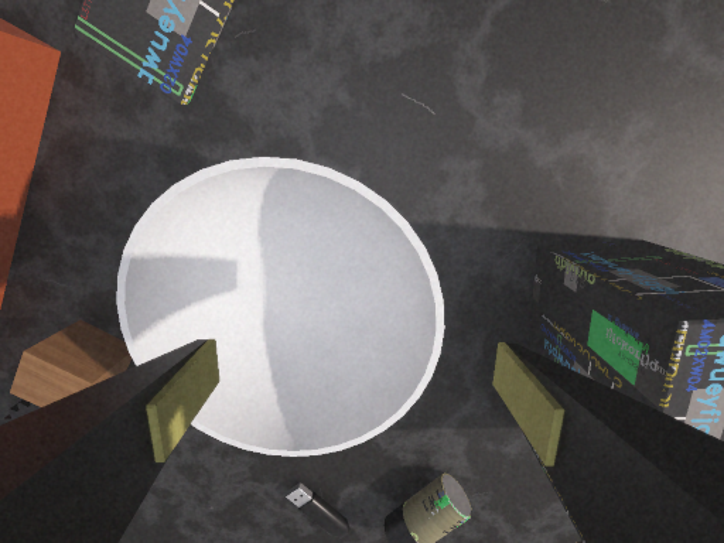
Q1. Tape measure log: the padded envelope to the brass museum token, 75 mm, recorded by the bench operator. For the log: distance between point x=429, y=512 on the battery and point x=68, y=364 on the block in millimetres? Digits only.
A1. 209

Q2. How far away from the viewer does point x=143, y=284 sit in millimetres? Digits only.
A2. 138

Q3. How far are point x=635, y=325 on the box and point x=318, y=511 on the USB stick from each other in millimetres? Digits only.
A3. 211

